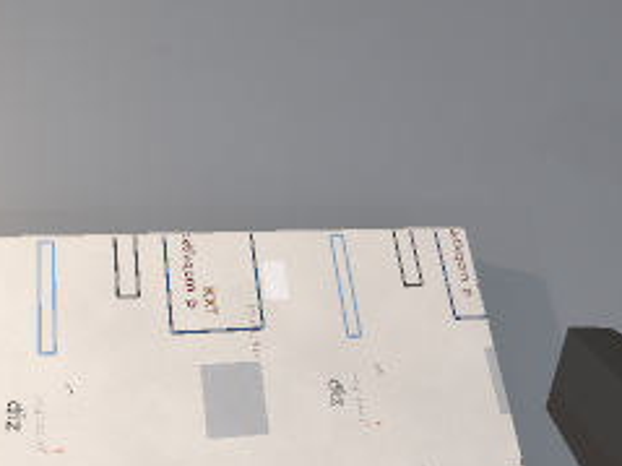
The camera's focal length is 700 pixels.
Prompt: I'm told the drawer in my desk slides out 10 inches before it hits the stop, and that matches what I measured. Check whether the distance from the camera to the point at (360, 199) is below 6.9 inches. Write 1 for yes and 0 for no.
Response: 0

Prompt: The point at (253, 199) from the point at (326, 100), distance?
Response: 2 inches

